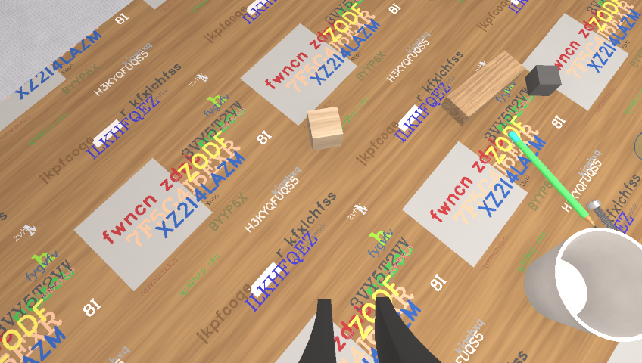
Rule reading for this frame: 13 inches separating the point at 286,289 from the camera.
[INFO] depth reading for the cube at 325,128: 14 inches
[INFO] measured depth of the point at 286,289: 13 inches
